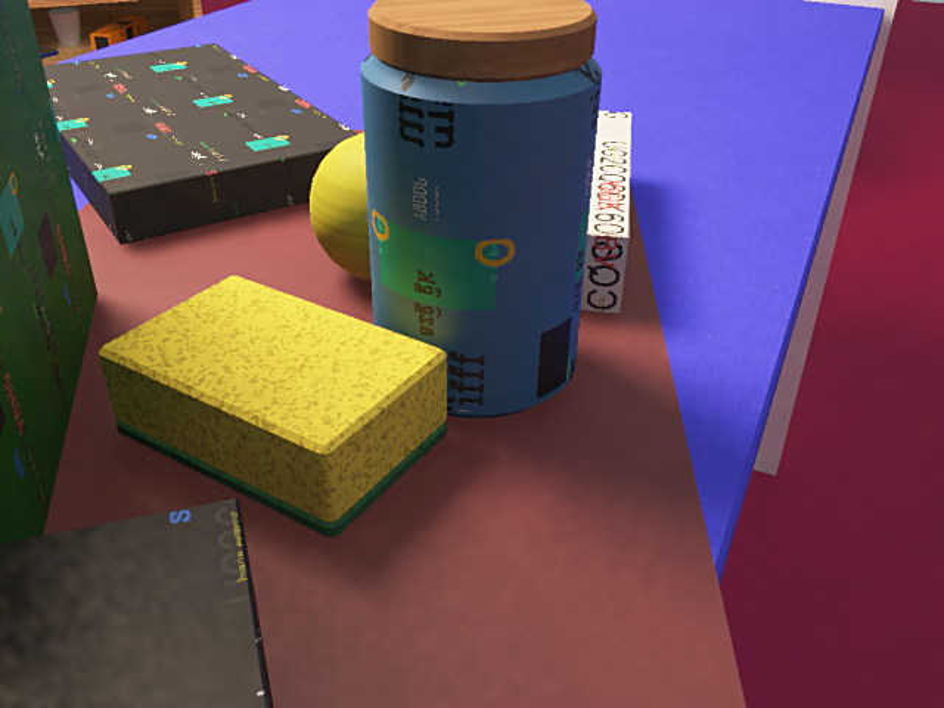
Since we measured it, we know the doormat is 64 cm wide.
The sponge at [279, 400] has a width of 7.6 cm.
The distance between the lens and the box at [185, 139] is 52.1 cm.
